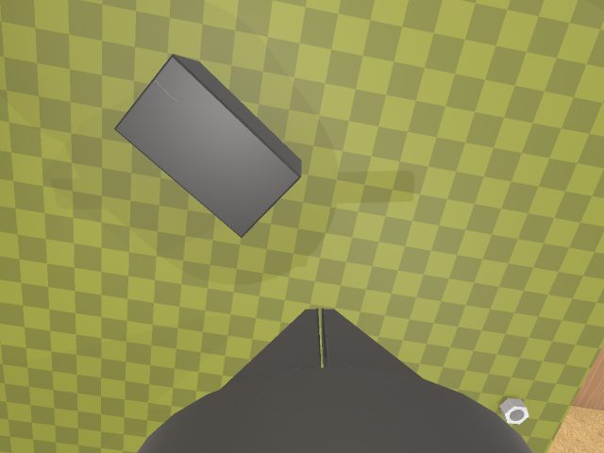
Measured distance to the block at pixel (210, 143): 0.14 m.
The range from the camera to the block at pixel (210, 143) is 0.14 m.
